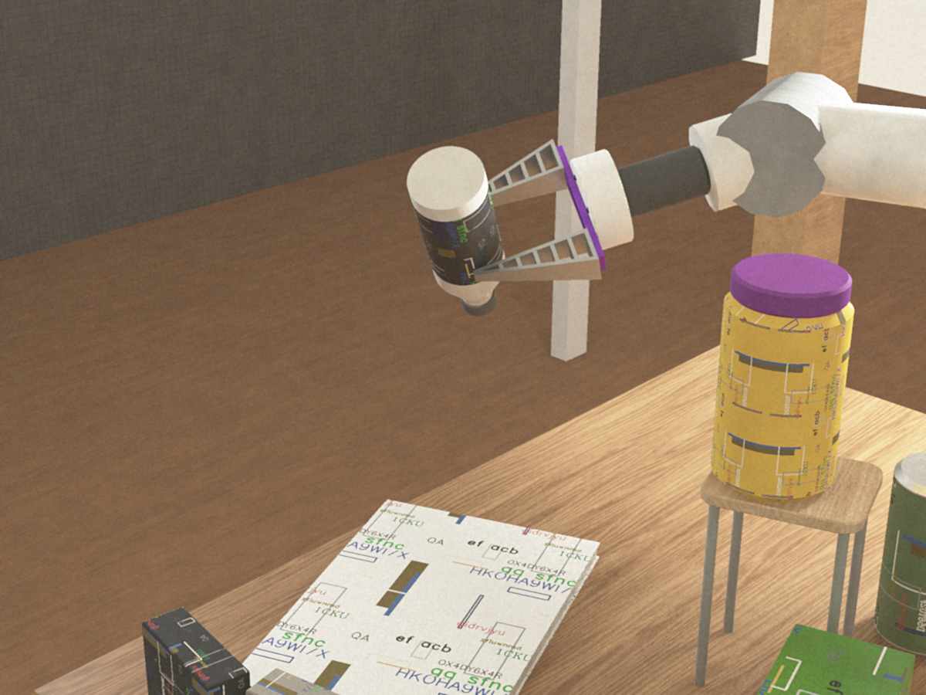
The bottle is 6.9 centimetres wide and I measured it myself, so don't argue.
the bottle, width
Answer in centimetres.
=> 6.9 centimetres.
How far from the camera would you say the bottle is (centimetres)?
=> 140.6 centimetres.
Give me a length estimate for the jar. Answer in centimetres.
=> 17.2 centimetres.
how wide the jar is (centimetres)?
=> 8.5 centimetres.
